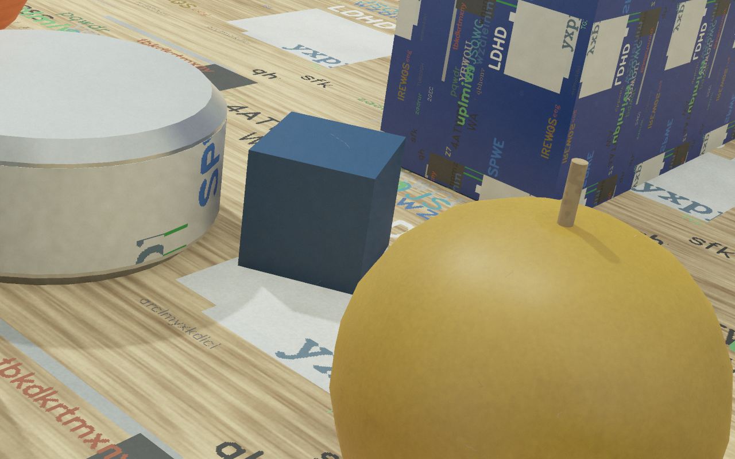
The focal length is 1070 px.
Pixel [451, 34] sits 30.1 cm from the camera.
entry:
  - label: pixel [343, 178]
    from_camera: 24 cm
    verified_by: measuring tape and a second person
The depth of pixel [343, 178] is 24 cm.
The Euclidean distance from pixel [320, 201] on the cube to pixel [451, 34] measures 8.2 cm.
